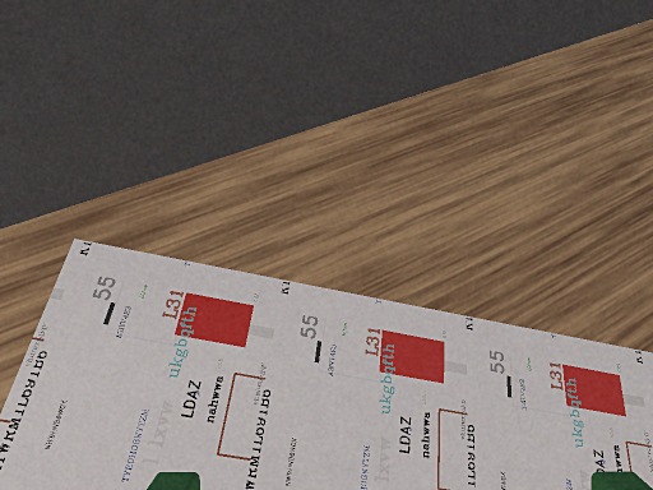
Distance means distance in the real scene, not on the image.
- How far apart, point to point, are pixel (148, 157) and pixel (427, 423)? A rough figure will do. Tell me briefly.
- Looks like 91 cm.
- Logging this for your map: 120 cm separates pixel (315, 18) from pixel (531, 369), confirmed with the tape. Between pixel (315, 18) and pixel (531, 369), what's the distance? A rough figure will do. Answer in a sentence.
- It's 120 cm, as stated.
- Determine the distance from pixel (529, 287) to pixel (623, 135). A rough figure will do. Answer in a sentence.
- It comes to 13 cm.
